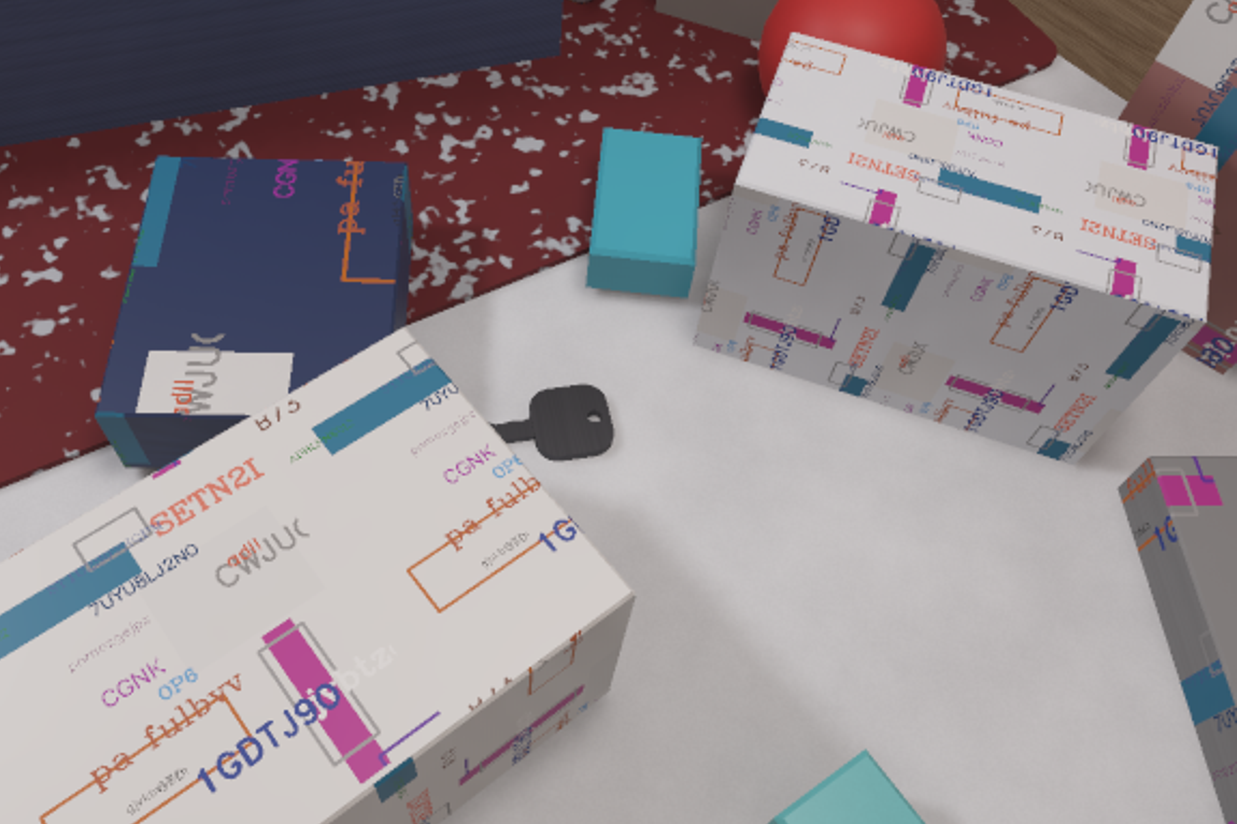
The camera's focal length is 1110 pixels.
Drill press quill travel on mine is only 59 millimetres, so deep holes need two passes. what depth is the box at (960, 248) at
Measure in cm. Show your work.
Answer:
Real size ≈ 11.6 cm
Edge pixels: (732, 193), (1205, 322)
Apparent size = √((1205 - 732)² + (322 - 193)²) = 490 px
Distance from the camera = focal length × real size / apparent size = 1110 × 11.6 / 490 = 26.3 cm
